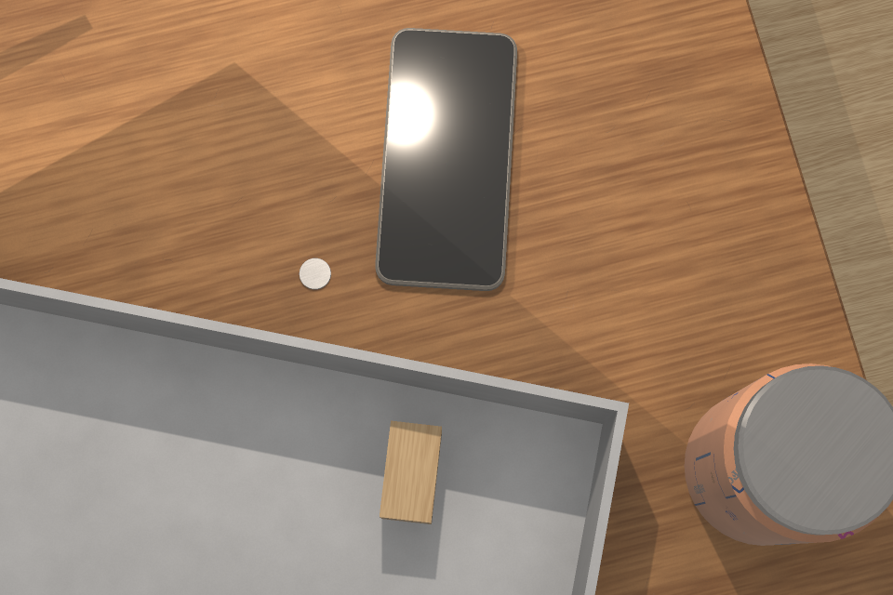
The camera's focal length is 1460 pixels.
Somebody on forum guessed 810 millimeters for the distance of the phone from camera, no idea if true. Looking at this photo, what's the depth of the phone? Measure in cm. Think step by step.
Actual size ≈ 7.4 cm
Edges: (383, 155), (510, 163)
Size in the image = √((510 - 383)² + (163 - 155)²) = 127 px
Distance = focal length · actual size / size in the image = 1460 · 7.4 / 127 = 85.1 cm
